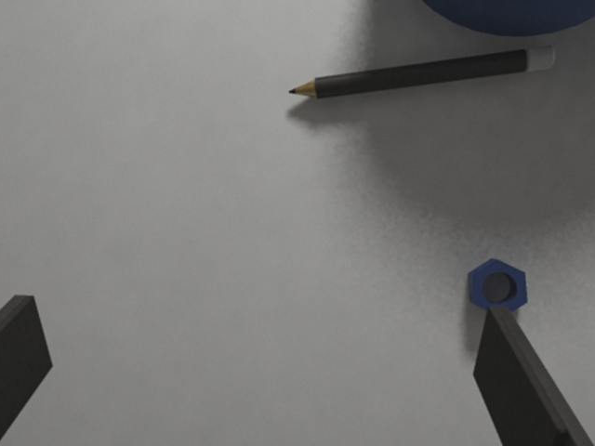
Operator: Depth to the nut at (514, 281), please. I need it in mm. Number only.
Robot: 175
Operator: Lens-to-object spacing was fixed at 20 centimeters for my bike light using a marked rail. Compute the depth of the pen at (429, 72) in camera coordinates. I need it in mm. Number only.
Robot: 185
